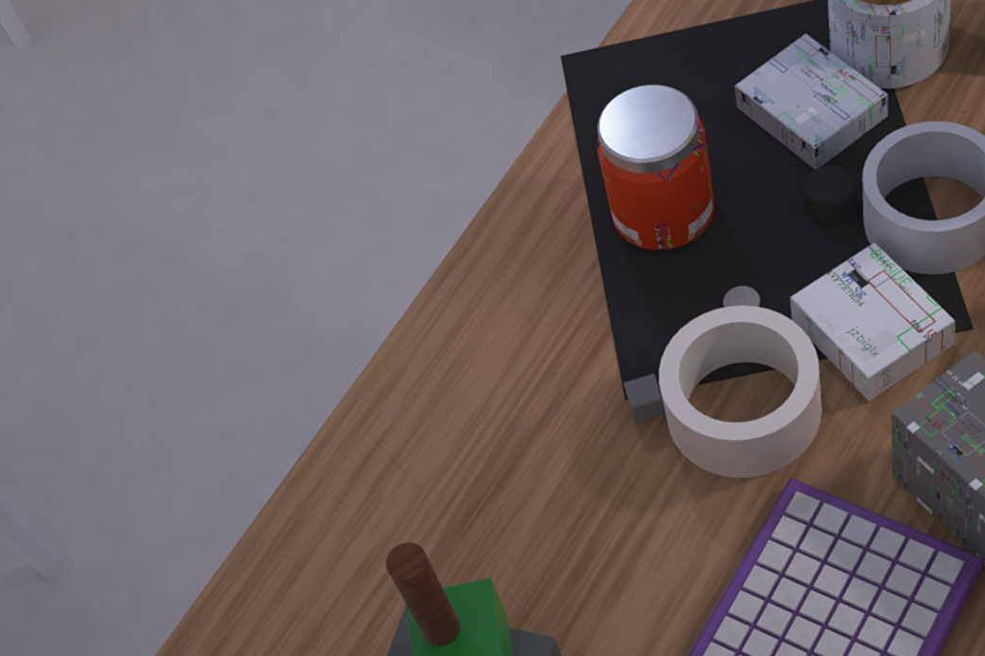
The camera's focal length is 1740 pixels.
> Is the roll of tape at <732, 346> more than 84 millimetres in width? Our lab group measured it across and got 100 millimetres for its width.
Yes
